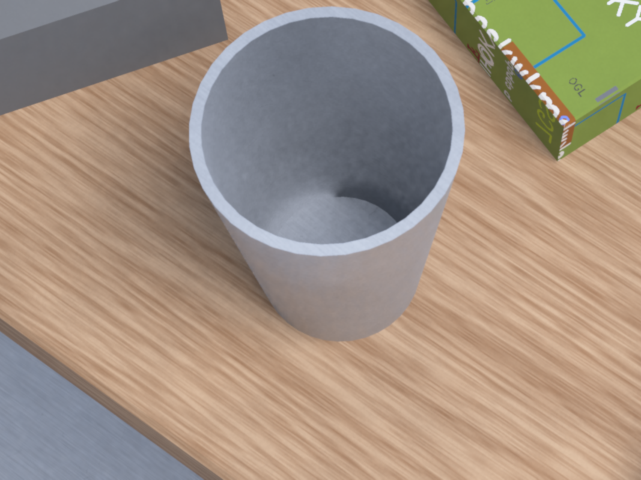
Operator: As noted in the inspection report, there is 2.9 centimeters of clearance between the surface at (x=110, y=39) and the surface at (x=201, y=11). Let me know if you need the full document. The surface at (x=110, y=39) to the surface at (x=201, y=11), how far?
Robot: 2.9 centimeters
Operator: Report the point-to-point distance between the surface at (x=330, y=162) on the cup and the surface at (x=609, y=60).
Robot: 8.9 centimeters
